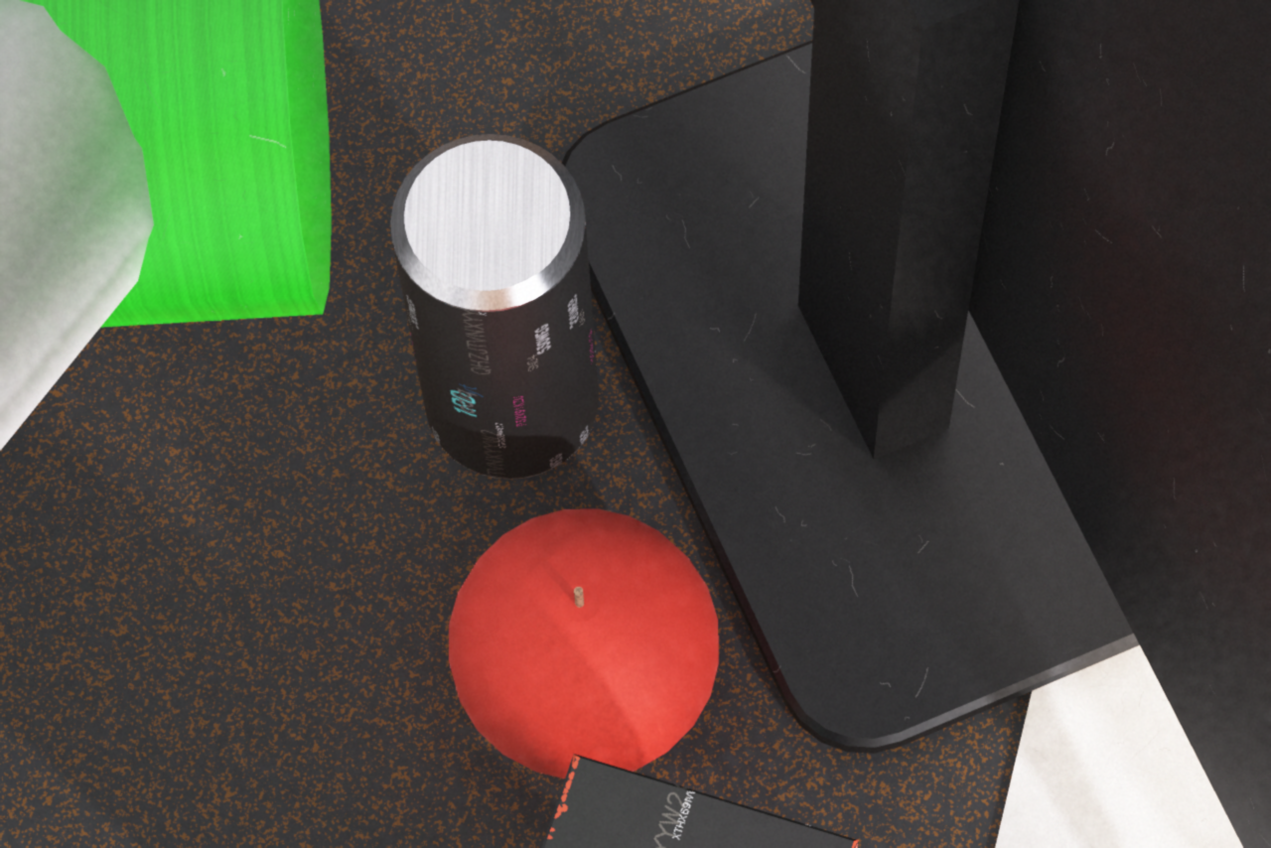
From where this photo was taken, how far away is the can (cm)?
96.6

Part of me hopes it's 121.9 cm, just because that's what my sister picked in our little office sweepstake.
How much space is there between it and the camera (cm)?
96.6

